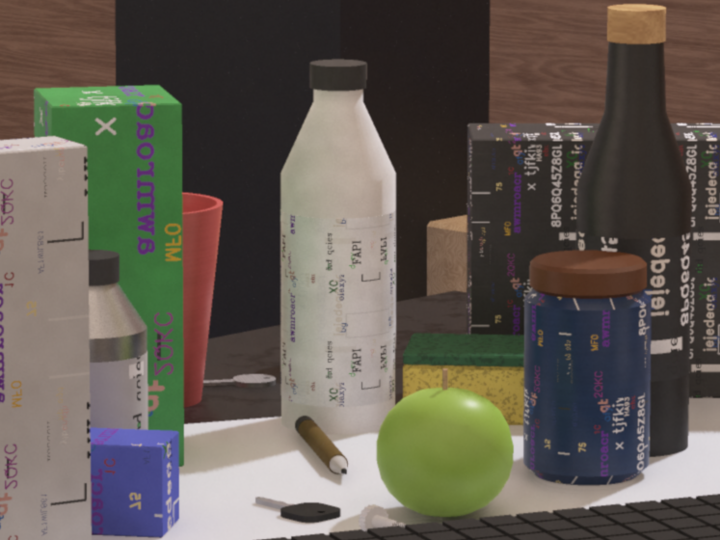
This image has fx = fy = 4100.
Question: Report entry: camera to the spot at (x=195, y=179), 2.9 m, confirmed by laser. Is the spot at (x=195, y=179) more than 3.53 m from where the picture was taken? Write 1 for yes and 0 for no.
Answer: 0

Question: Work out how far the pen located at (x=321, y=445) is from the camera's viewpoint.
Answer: 1.57 m.

